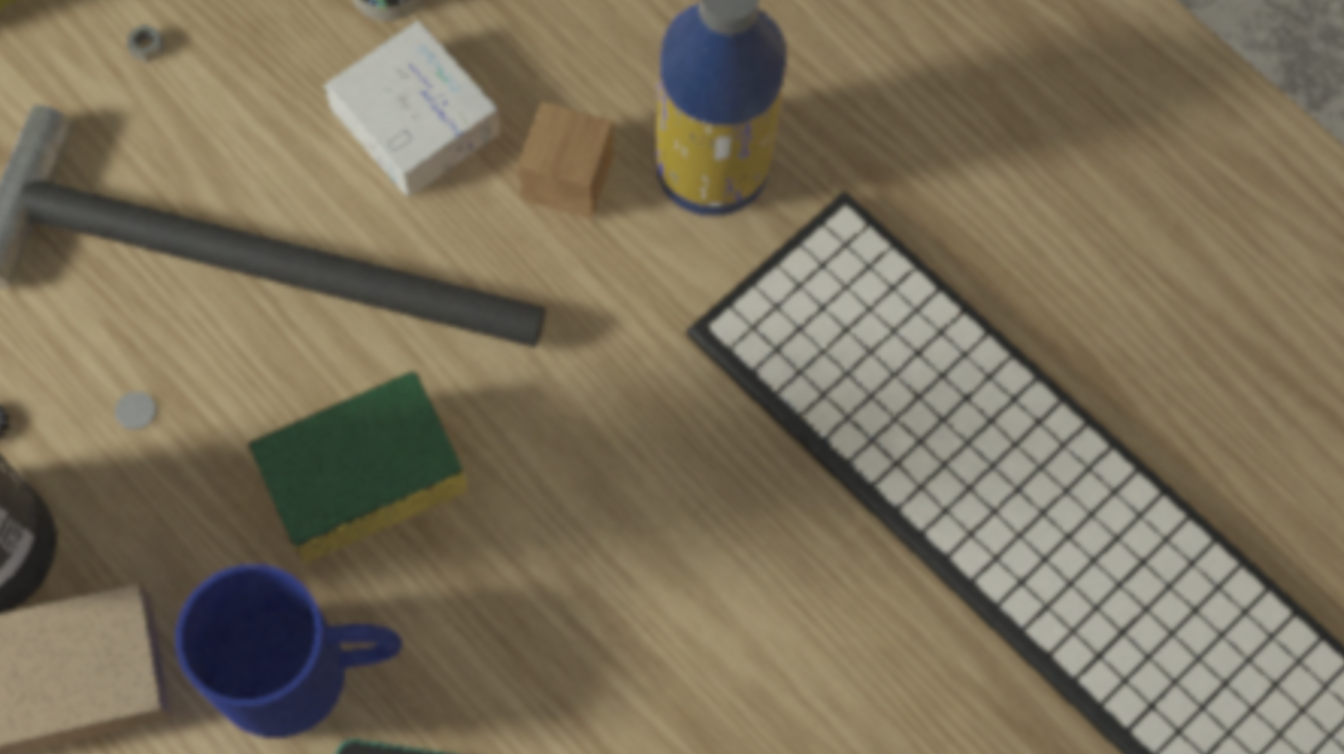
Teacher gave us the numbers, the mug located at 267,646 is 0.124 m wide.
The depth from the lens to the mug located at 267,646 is 1.285 m.
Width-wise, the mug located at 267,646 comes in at 0.124 m.
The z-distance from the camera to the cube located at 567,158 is 1.341 m.
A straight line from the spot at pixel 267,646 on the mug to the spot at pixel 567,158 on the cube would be 0.416 m long.
